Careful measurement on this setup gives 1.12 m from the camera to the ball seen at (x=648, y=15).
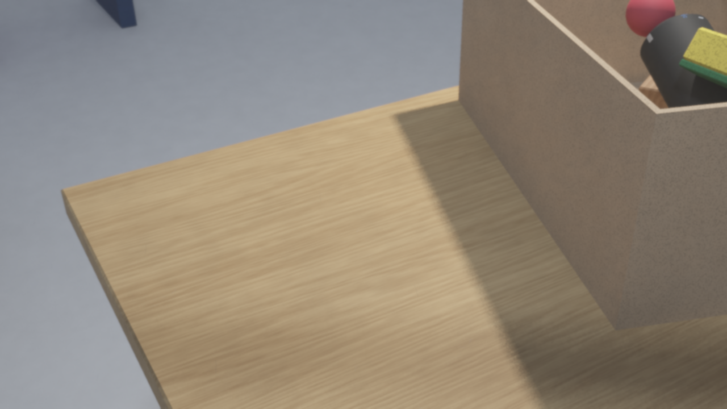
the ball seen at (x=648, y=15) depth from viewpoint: 1.12 m
